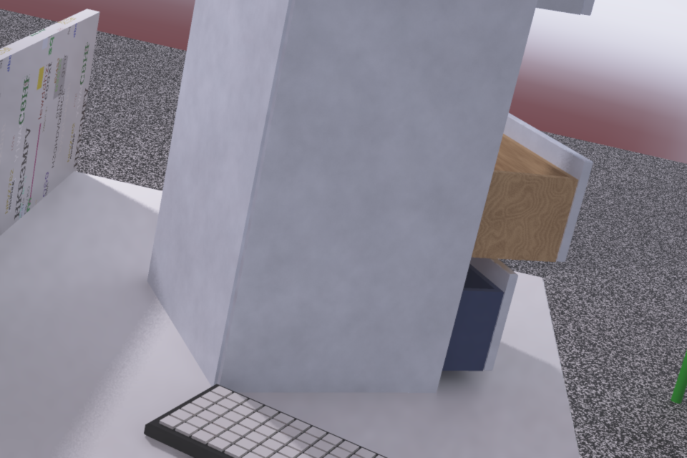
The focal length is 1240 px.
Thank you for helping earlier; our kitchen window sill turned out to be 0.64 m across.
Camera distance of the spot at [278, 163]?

1.26 m

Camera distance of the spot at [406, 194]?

1.33 m

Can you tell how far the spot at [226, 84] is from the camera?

1.36 m

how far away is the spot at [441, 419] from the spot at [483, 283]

0.19 m

